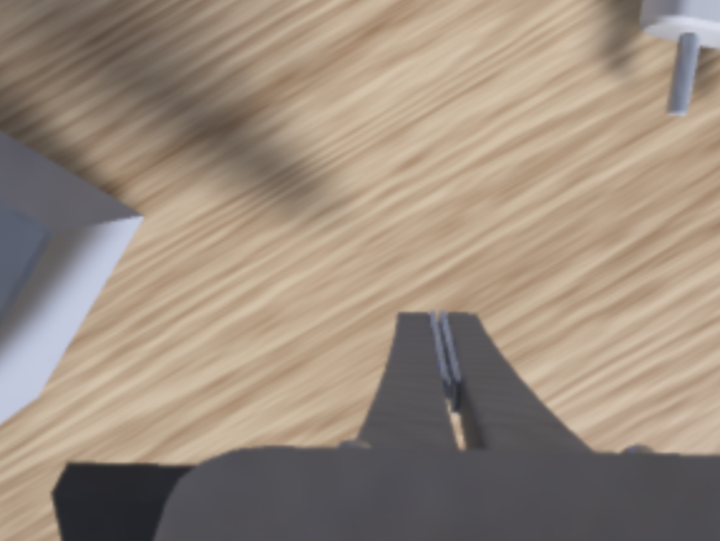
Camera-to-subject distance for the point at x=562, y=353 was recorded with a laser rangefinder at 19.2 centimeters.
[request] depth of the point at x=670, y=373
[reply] Approx. 19.4 centimeters.
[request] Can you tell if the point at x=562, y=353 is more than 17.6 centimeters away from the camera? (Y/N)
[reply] Y.
